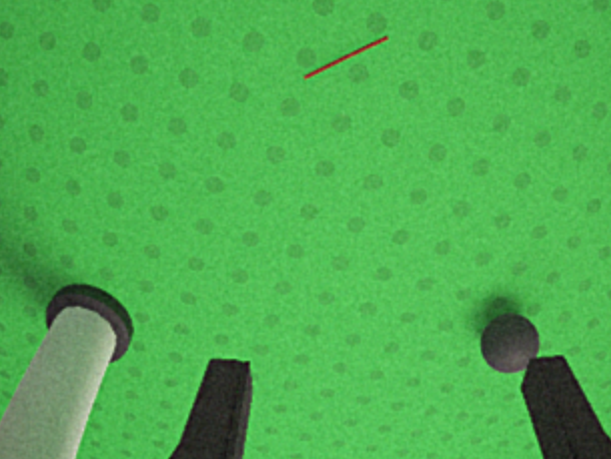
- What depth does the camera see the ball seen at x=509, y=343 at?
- About 44.2 centimetres.
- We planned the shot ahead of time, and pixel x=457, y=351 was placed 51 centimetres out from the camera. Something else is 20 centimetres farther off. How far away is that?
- 71 centimetres.
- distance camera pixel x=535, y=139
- About 39.7 centimetres.
